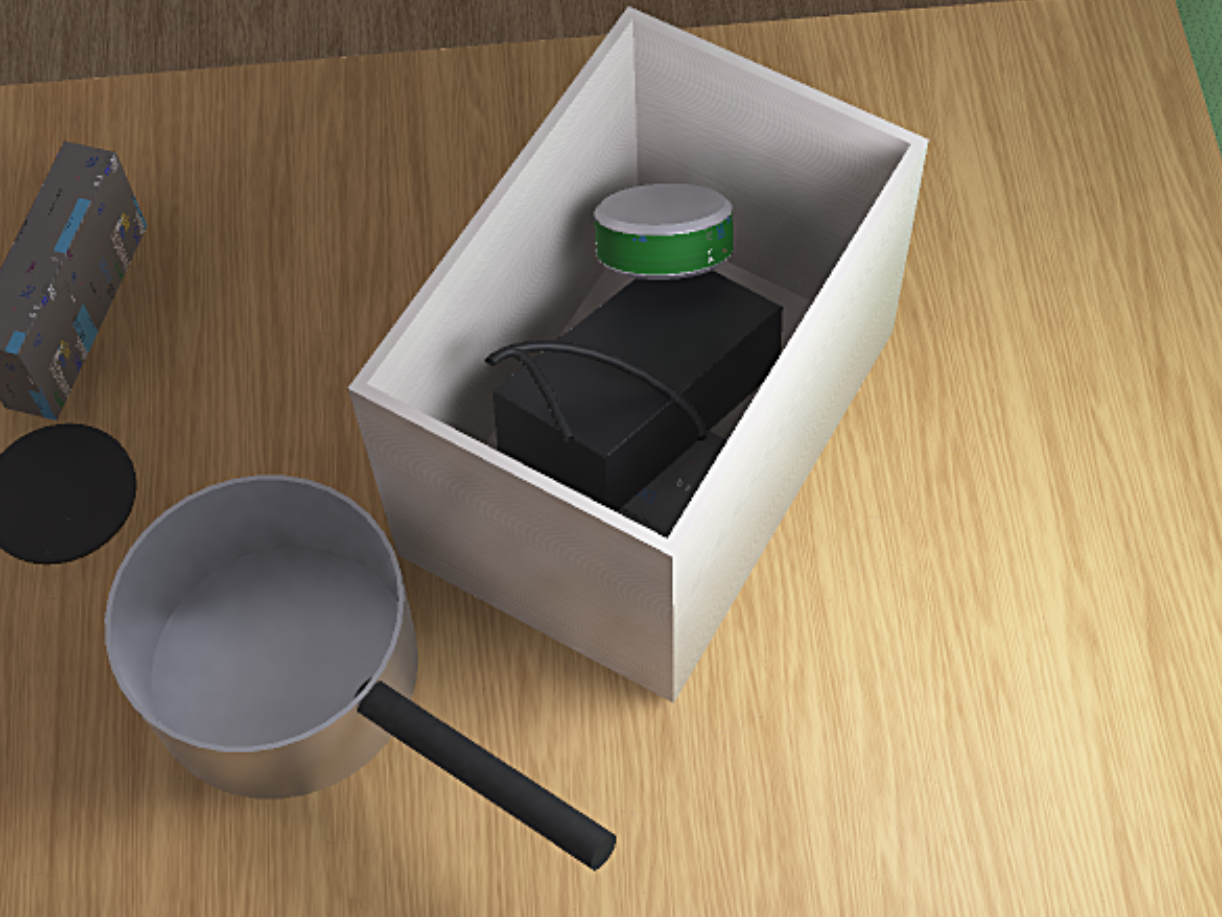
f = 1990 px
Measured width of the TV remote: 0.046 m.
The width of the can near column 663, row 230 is 0.08 m.
